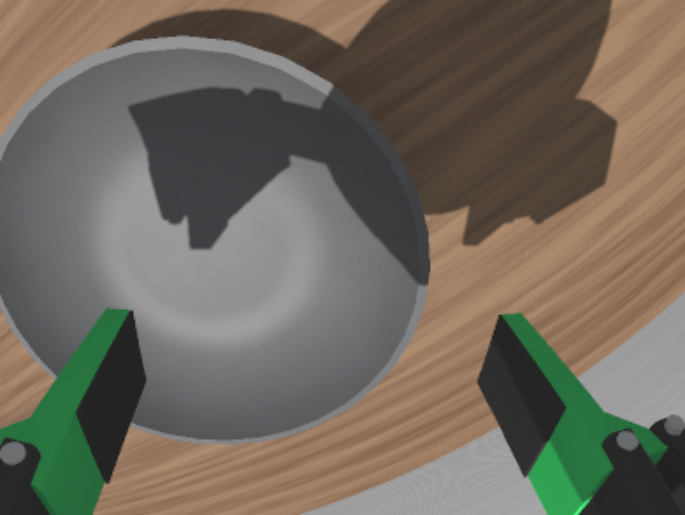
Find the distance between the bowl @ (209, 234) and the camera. It's about 5.7 inches away.
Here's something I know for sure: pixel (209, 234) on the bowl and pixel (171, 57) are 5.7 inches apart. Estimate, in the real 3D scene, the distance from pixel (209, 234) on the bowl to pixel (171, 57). Straight line: 5.7 inches.
